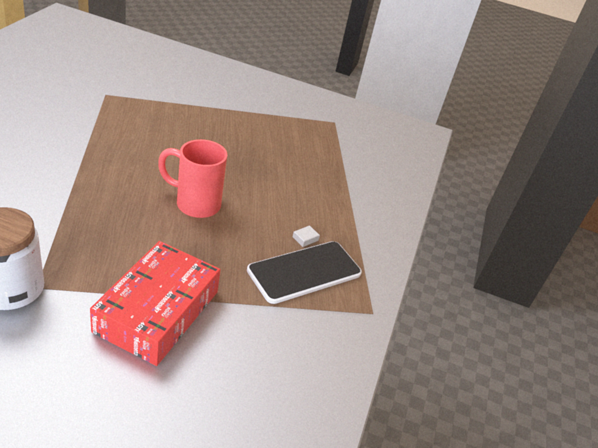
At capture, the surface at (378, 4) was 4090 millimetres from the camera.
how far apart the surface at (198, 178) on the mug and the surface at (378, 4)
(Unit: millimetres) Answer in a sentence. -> I get 3605 millimetres.
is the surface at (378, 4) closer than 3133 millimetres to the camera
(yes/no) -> no
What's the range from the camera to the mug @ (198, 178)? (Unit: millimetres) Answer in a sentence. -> The camera is 824 millimetres from the mug @ (198, 178).
